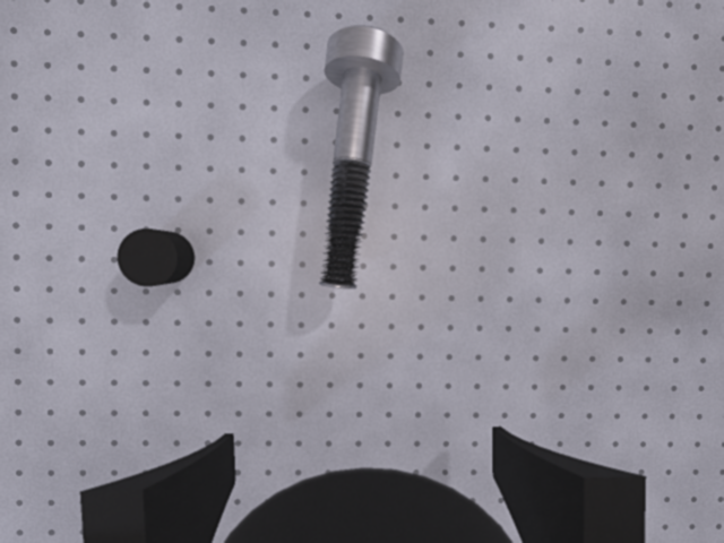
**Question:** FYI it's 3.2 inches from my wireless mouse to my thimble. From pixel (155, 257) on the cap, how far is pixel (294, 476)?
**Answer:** 3.3 inches.

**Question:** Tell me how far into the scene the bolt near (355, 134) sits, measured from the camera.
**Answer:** 4.1 inches.

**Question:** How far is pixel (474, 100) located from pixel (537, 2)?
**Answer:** 1.5 inches.

